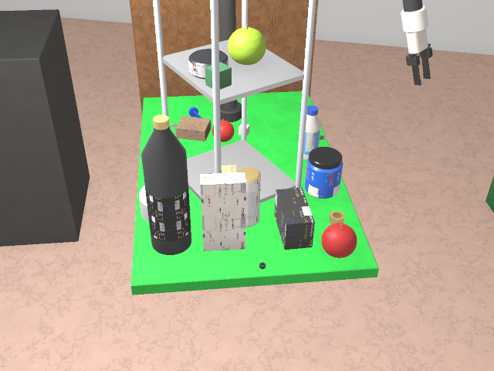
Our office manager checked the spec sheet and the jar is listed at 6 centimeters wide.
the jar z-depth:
99 centimeters
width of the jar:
6 centimeters
